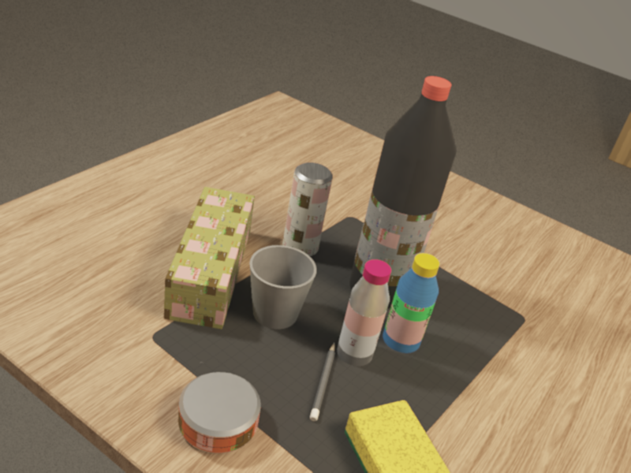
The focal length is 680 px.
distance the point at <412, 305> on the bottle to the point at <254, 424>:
0.239 m
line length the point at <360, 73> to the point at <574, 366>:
3.309 m
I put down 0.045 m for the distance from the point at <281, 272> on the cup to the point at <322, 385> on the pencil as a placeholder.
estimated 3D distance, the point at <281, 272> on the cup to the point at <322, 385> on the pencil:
0.167 m
